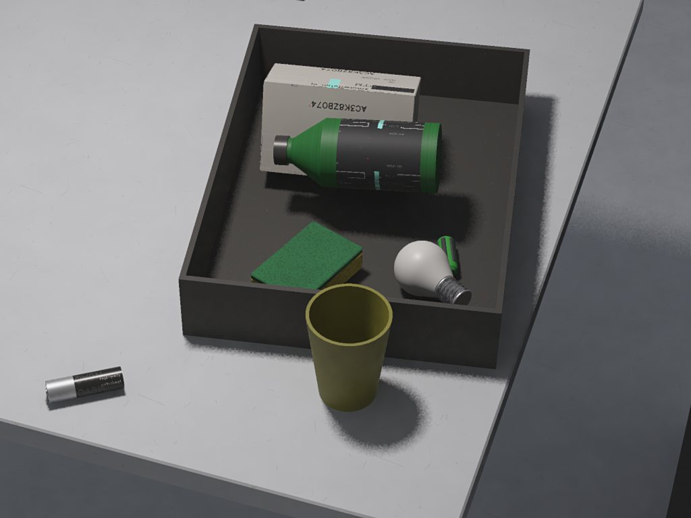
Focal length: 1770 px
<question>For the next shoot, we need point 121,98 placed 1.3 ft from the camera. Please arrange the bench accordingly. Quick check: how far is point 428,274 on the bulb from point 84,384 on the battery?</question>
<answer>1.1 ft</answer>
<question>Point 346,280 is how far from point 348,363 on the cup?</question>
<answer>0.6 ft</answer>
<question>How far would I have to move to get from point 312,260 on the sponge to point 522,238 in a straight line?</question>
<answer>0.7 ft</answer>
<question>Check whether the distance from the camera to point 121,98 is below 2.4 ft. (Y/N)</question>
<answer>N</answer>
